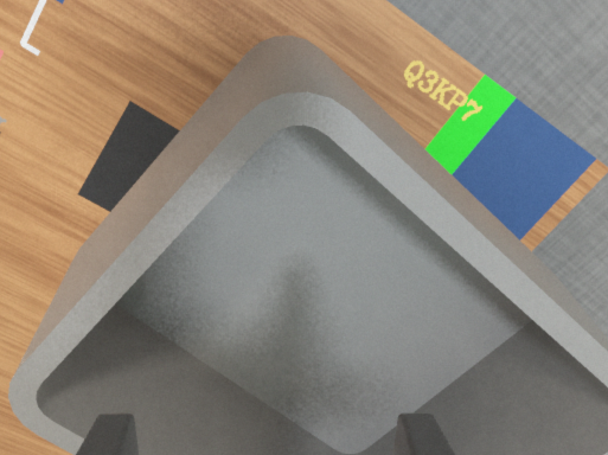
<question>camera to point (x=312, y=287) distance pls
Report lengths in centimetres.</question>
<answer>23.2</answer>
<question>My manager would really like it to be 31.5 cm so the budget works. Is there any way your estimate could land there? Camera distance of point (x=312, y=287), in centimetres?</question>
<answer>23.2</answer>
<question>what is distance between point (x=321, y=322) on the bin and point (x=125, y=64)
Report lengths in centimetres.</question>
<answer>11.6</answer>
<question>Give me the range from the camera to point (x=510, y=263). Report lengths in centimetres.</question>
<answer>15.7</answer>
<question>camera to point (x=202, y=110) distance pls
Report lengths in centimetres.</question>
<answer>19.4</answer>
